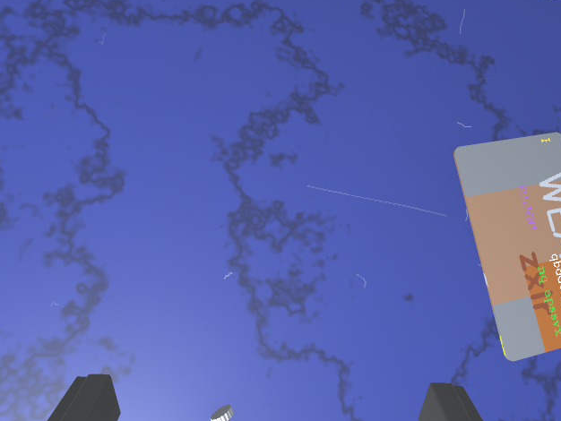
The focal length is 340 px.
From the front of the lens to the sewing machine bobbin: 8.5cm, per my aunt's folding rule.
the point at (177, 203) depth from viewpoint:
11.9cm
